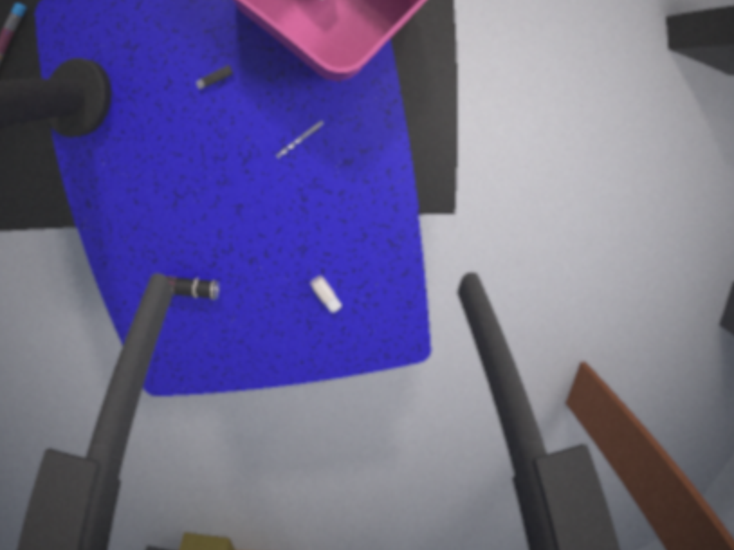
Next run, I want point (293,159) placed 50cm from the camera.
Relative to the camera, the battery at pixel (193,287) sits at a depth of 38.3cm.
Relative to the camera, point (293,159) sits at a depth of 36.3cm.
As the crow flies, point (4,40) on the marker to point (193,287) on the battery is 40.2cm.
